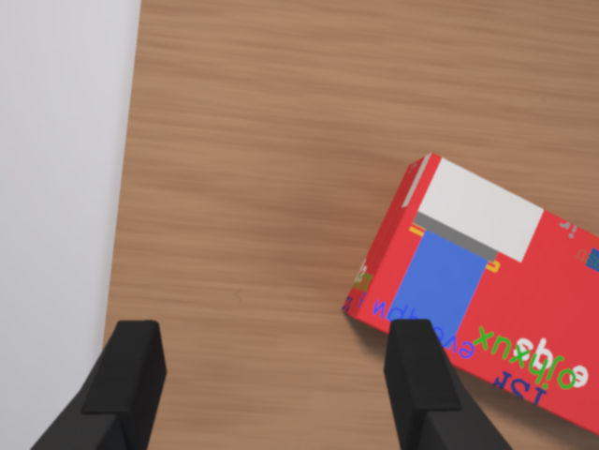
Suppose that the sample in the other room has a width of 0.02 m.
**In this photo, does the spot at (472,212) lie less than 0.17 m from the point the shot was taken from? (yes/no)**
No.

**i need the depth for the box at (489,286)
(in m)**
Roughly 0.231 m.

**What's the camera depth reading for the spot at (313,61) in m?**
Roughly 0.266 m.

